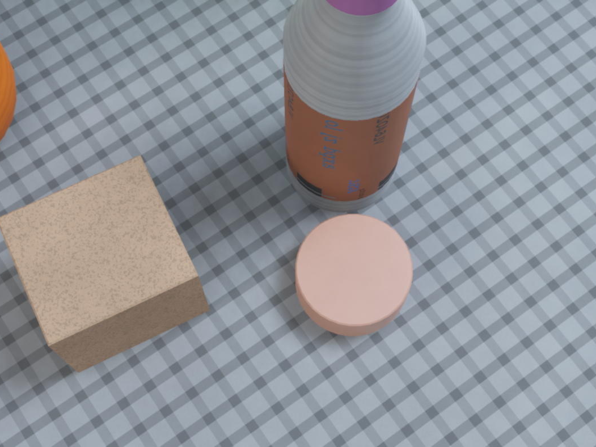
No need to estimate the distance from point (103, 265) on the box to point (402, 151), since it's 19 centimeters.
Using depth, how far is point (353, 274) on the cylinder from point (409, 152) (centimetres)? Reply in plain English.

It comes to 9.2 cm.

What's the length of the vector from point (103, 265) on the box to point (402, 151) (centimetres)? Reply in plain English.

Straight line: 19 cm.

